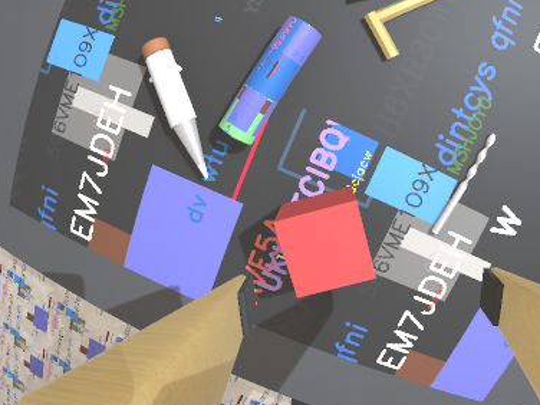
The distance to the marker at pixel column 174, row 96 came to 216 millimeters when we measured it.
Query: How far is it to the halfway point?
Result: Going by the figure you gave, it's 108 millimeters.
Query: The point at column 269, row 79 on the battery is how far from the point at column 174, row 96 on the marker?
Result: I get 54 millimeters.
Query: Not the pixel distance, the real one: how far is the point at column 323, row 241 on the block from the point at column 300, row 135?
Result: It comes to 65 millimeters.
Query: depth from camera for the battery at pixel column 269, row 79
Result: The depth is 202 millimeters.
